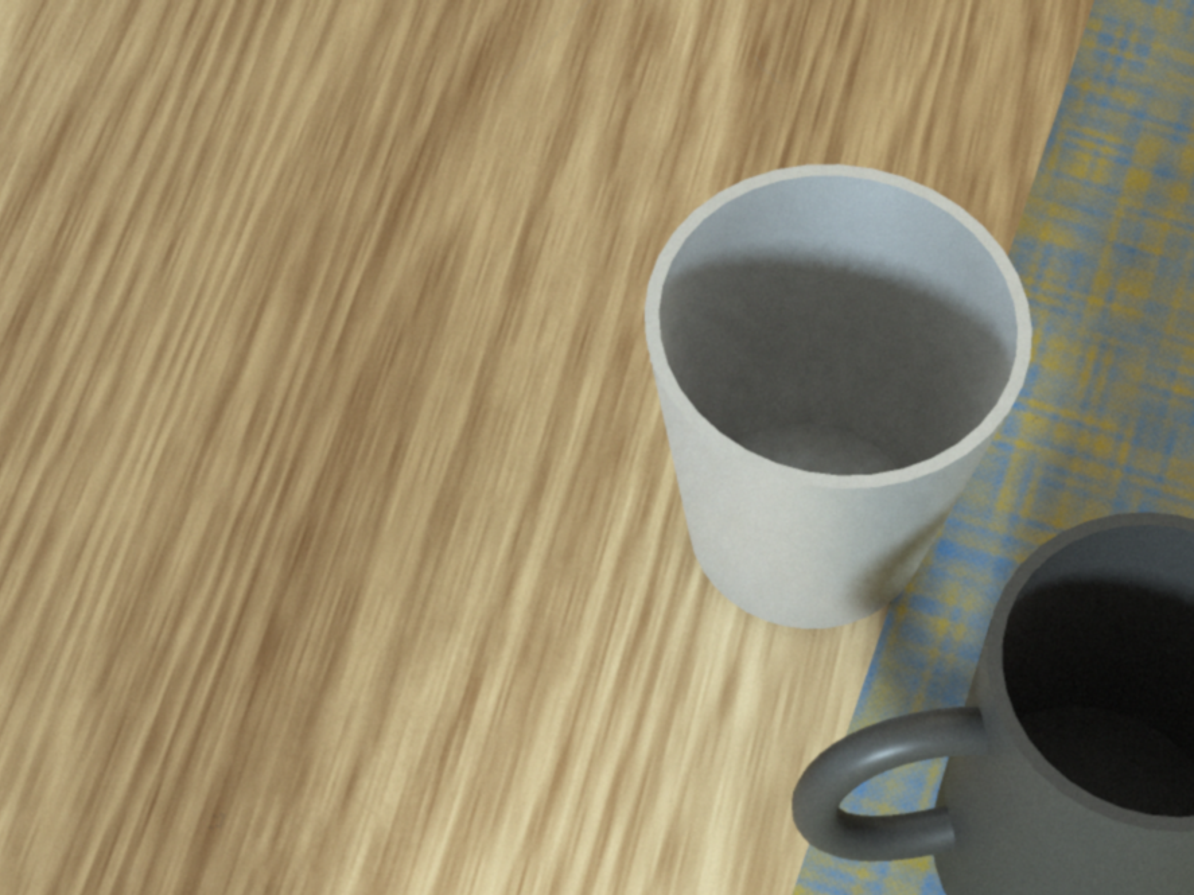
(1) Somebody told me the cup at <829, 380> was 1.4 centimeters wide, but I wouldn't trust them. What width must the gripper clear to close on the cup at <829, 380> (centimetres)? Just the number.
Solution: 7.9
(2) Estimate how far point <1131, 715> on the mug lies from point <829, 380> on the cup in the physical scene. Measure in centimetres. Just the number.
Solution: 10.8
